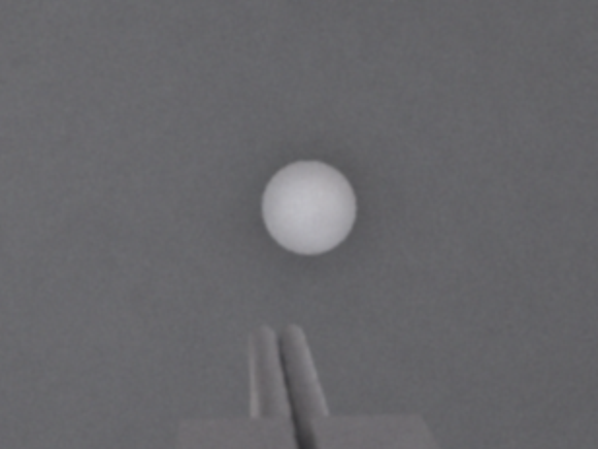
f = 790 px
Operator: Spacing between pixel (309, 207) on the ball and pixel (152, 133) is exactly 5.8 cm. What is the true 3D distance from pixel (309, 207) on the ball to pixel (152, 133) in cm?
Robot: 5.8 cm
